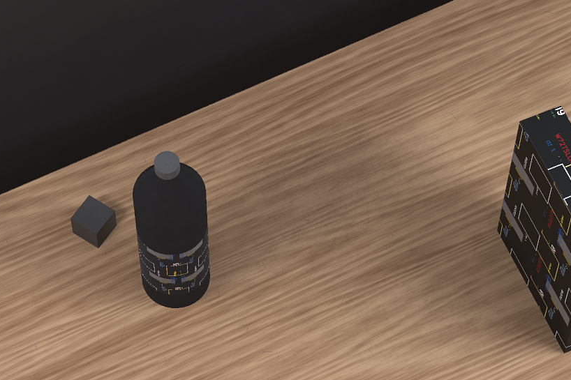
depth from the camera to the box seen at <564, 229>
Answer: 2.64 m
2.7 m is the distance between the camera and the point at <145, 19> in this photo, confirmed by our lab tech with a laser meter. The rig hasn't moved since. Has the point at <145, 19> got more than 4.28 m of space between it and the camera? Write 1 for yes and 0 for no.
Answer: 0
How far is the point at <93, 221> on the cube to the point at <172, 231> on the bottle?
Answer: 0.21 m
